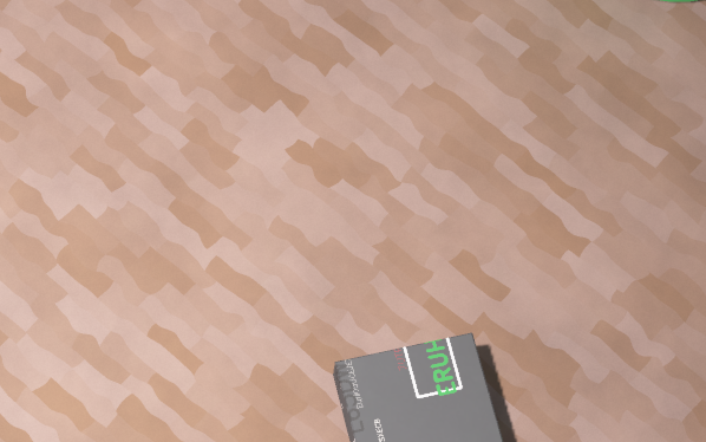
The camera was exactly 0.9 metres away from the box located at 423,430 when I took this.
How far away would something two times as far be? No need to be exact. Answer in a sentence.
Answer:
It works out to 1.8 metres.
